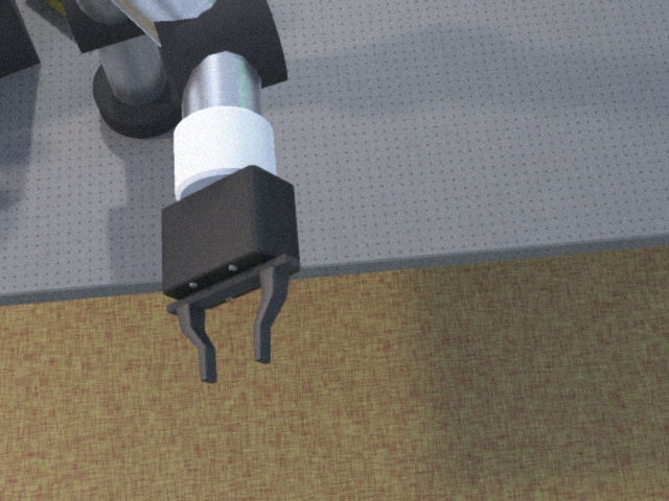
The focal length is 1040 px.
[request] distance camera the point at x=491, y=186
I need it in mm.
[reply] About 1012 mm.
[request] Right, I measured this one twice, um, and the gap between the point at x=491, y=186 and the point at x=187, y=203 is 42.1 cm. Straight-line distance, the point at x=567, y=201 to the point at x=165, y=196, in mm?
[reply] I get 390 mm.
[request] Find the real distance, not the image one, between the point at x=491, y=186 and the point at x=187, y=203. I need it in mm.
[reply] According to the information above, 421 mm.
